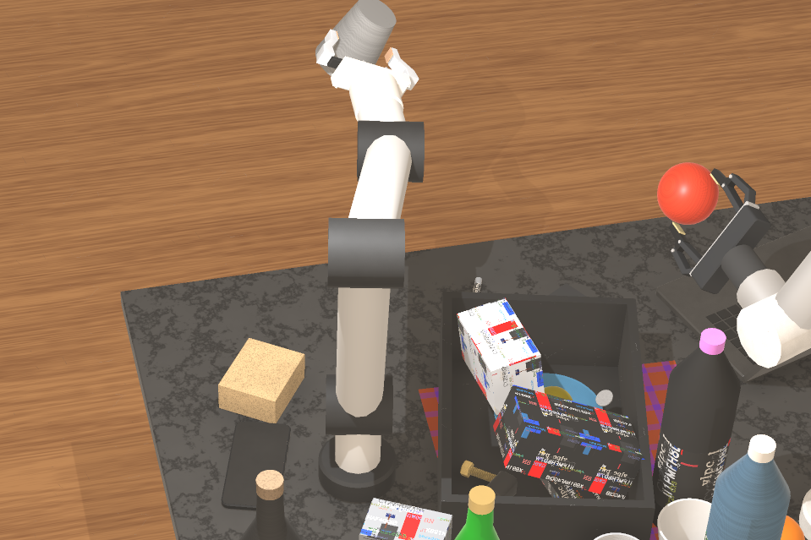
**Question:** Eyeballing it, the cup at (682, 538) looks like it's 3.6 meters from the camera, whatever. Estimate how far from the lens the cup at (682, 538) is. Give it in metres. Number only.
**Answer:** 2.67

